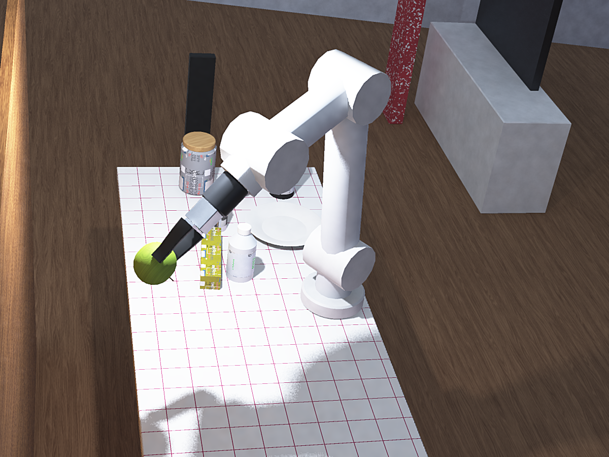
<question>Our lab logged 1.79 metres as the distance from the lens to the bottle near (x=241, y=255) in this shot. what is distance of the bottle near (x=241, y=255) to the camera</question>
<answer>1.79 metres.</answer>
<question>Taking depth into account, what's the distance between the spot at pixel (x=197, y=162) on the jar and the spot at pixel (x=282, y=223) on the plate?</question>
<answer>0.2 metres.</answer>
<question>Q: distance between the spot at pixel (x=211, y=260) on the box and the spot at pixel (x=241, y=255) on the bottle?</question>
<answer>0.06 metres.</answer>
